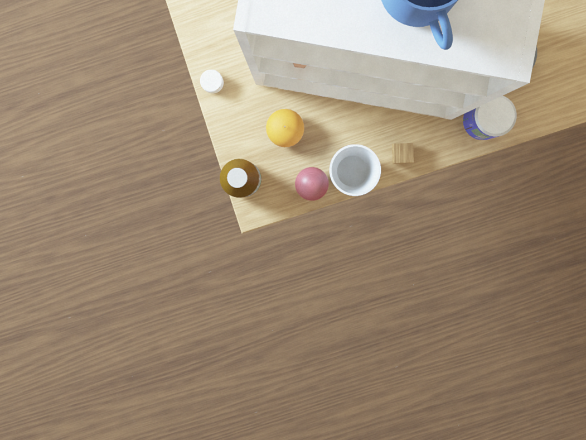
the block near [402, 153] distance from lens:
165.8 cm
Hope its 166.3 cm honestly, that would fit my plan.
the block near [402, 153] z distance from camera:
165.8 cm
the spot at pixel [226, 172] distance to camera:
155.8 cm
